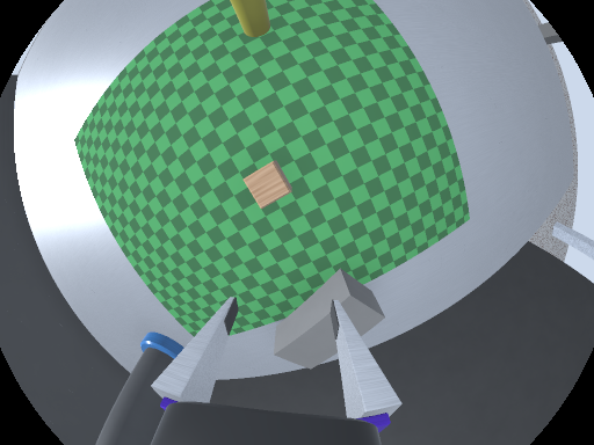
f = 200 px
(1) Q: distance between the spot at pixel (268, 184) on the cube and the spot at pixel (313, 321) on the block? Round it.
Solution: About 11 centimetres.
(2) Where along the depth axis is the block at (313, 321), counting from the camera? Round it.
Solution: About 15 centimetres.
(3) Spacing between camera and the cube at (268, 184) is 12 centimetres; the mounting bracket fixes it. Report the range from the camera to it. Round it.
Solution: 12 centimetres.
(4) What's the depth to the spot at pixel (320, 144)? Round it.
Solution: About 13 centimetres.
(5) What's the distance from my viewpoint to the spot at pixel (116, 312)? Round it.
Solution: About 20 centimetres.
